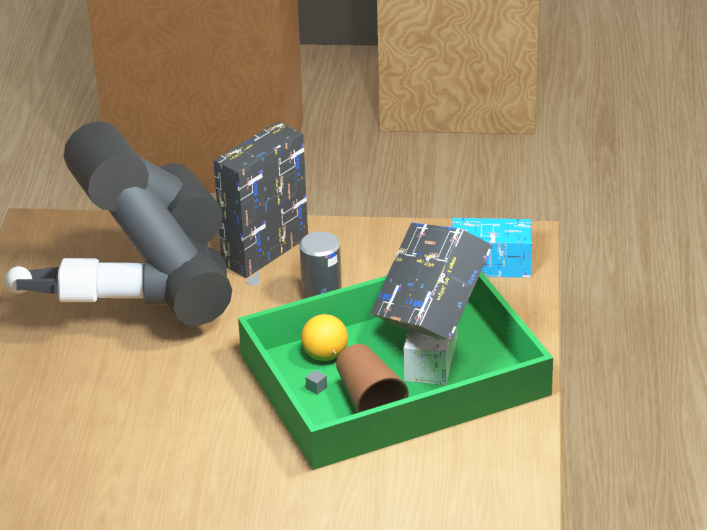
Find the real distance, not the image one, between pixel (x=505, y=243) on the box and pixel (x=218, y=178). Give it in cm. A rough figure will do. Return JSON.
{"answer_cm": 48}
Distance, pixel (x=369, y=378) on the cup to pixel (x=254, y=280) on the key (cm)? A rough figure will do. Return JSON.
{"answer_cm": 42}
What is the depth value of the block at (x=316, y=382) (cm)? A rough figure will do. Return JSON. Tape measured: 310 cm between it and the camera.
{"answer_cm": 310}
